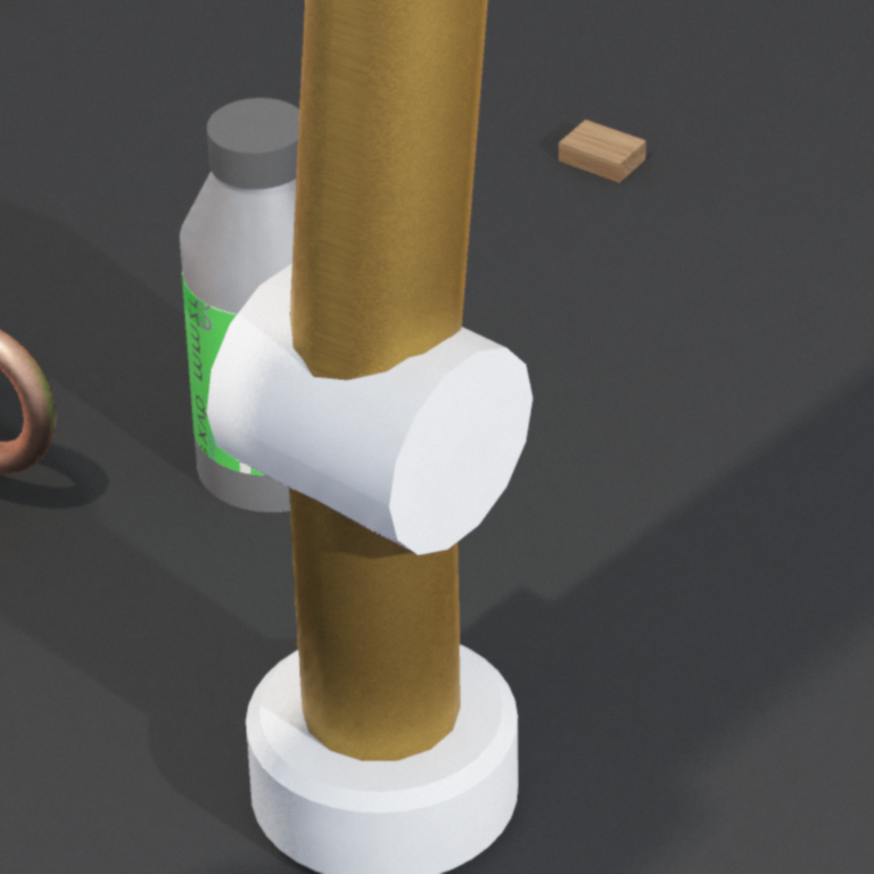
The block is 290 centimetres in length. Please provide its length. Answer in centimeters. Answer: It looks closer to 3 centimetres, so I'd double-check that 290 centimetres.
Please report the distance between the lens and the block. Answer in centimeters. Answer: 131 centimetres
